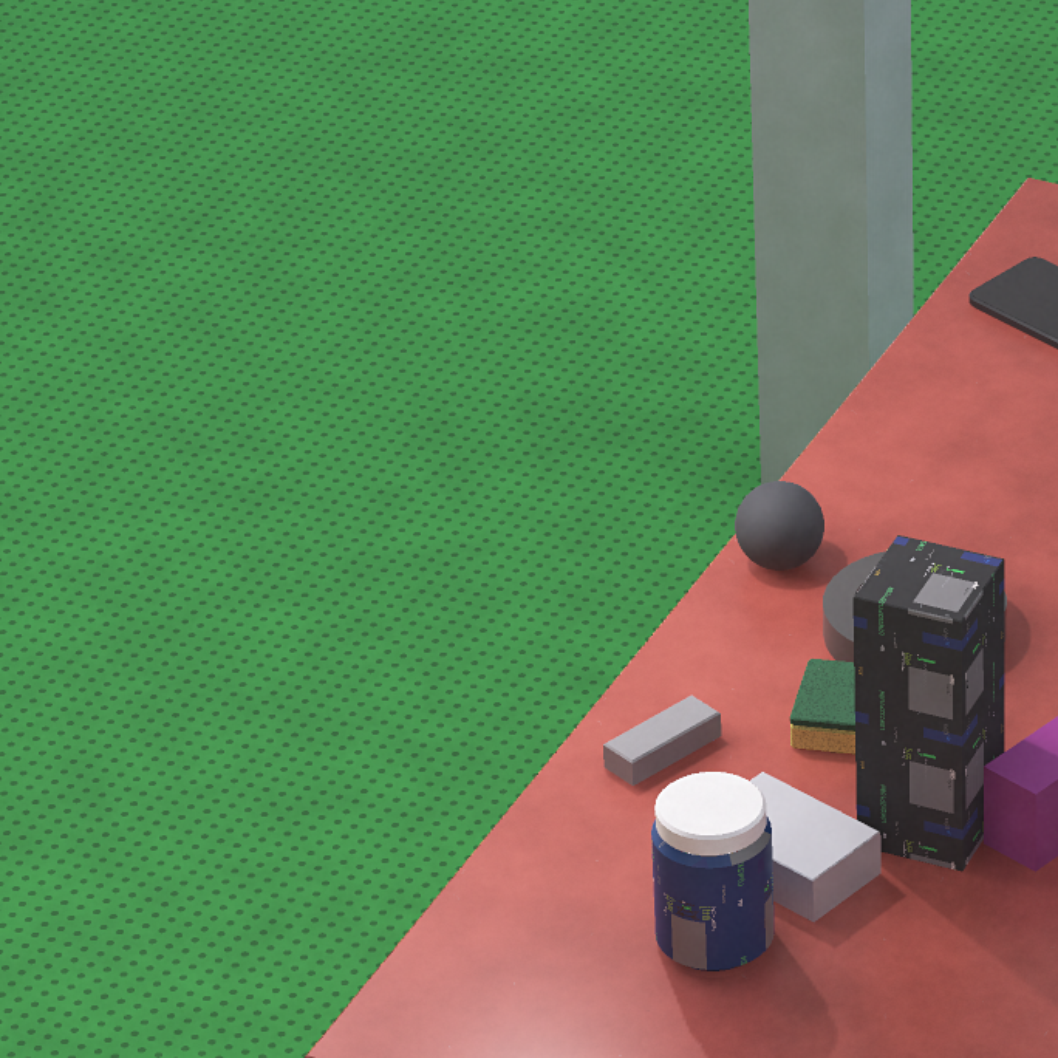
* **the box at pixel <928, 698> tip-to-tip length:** 0.6 feet
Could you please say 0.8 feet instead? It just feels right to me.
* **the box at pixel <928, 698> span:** 0.6 feet
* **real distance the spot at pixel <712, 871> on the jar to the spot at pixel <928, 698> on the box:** 0.6 feet
